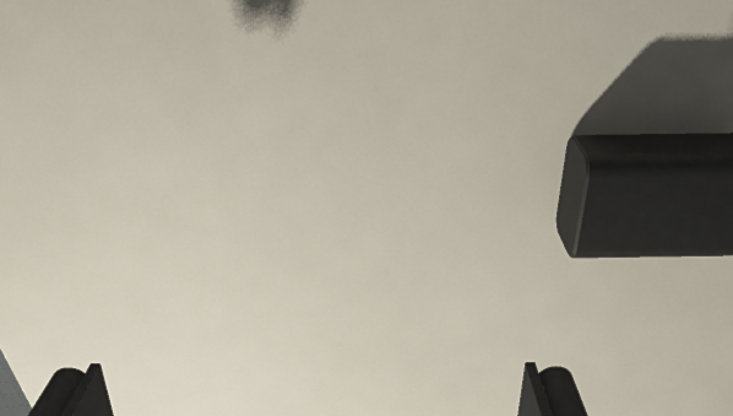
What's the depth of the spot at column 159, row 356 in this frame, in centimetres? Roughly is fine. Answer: The spot at column 159, row 356 sits about 20 cm away.
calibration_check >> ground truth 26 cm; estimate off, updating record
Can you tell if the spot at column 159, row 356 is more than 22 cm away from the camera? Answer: yes
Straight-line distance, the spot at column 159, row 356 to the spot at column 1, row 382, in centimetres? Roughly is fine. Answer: It comes to 181 cm.
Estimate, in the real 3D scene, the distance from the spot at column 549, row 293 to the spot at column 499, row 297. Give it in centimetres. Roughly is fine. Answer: It comes to 2 cm.
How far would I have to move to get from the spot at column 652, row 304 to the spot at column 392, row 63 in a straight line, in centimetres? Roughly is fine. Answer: It comes to 14 cm.
